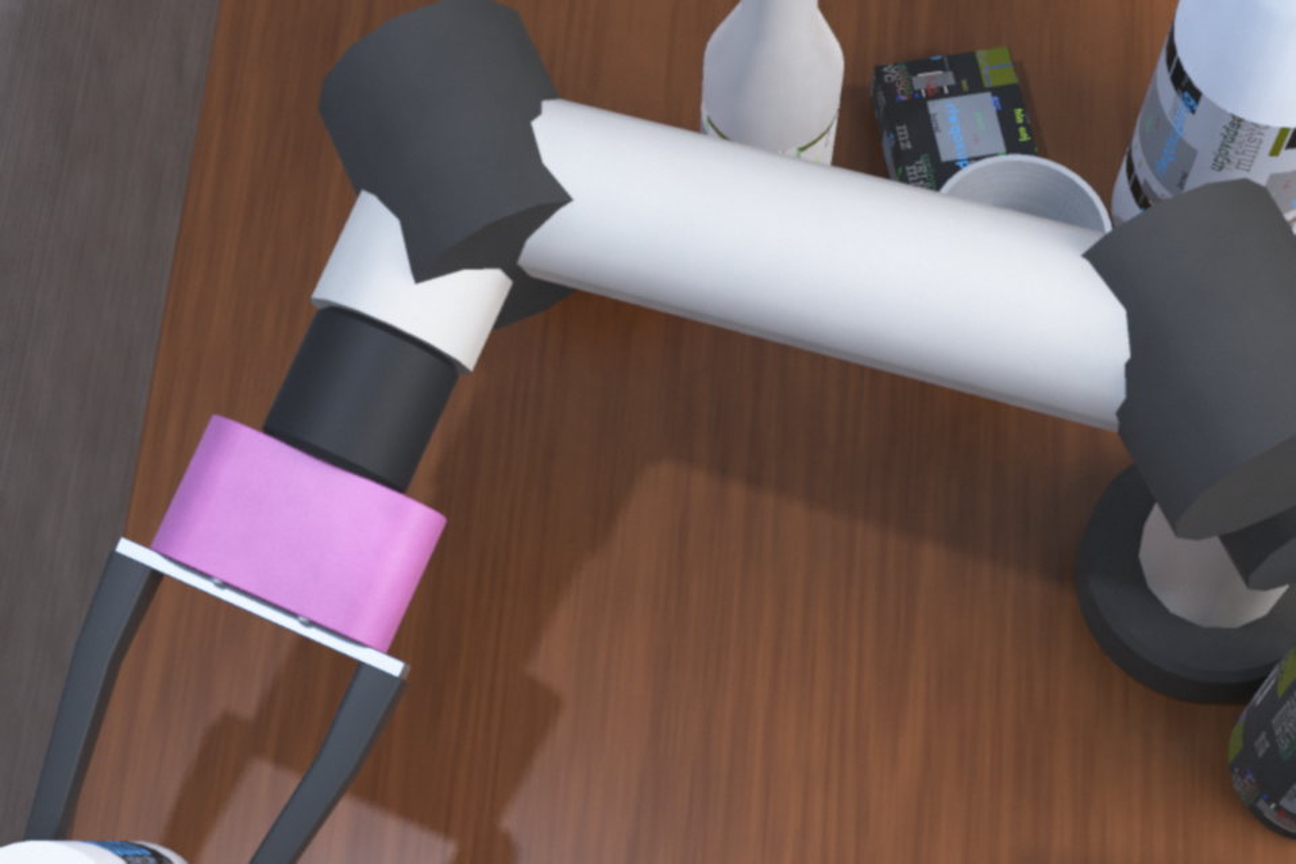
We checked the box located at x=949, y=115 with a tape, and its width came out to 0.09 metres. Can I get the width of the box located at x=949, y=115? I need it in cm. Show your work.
Actual size ≈ 9.0 cm (from the question)
There's nothing to calculate: the width is 9.0 cm.
